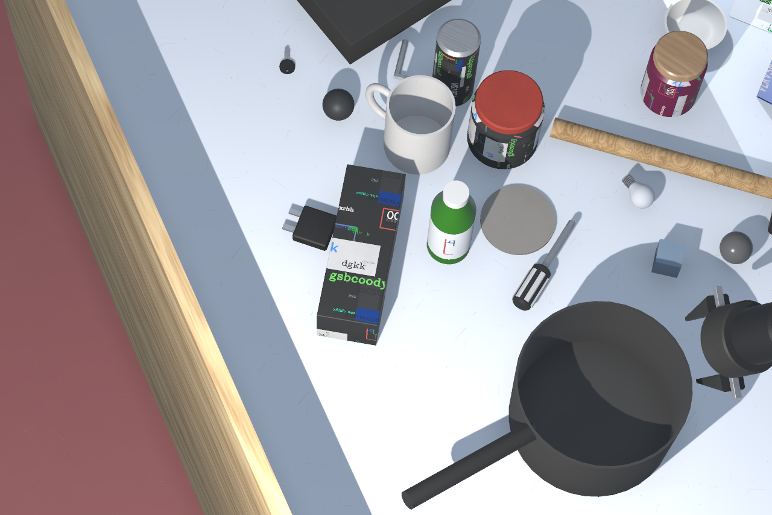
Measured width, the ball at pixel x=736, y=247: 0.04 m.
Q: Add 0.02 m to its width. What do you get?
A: 0.06 m.
